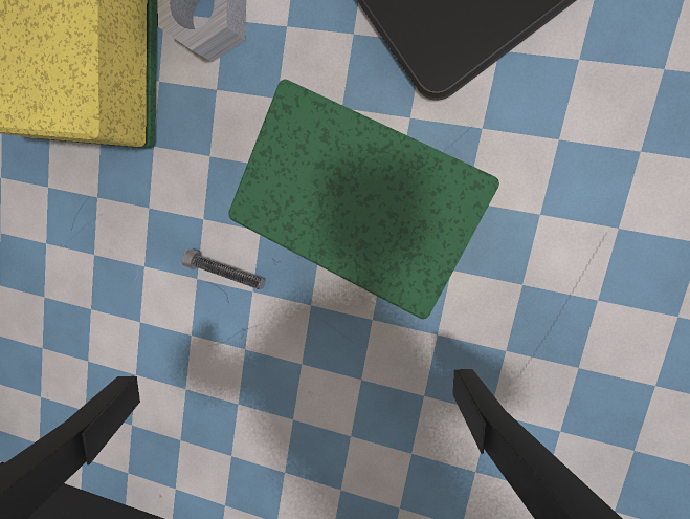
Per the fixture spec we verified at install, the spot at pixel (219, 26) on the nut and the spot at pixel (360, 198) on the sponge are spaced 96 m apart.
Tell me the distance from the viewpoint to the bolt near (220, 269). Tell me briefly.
Close to 211 mm.
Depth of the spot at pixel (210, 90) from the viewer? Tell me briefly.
Depth: 207 mm.
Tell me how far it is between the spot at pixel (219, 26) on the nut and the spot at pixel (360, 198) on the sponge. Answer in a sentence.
96 m can't be right. It looks like about 96 mm.
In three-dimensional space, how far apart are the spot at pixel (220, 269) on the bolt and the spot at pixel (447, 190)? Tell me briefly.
115 mm or so.
